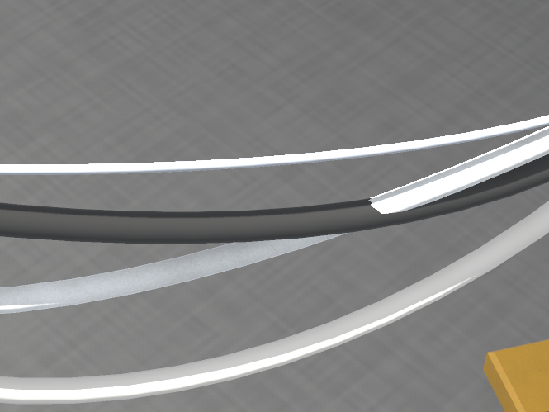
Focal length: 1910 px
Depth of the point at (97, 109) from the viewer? approximately 89.2 cm
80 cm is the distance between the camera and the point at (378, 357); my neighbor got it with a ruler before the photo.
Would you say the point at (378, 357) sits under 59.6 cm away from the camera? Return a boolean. false
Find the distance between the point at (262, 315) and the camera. approximately 81 cm
